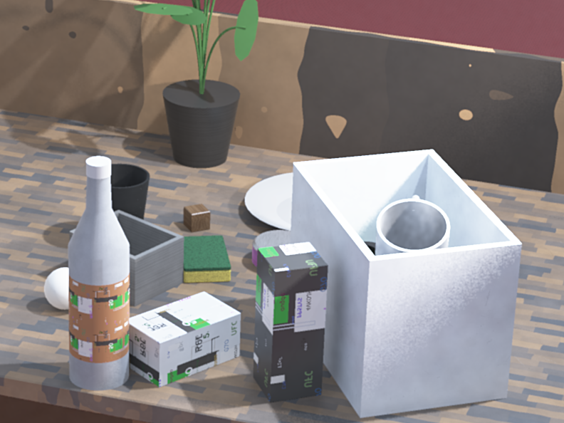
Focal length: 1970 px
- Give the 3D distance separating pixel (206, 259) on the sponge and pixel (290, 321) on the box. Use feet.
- Around 1.2 ft.
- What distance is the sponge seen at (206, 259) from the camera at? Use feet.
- Around 9.2 ft.
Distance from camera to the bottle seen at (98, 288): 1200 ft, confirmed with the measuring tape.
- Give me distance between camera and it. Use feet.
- I think there's been a mix-up: it looks like 8 ft, not 1200 ft.
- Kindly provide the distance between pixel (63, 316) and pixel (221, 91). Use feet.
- 2 ft
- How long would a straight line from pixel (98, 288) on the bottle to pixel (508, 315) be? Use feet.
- Looks like 1.7 ft.
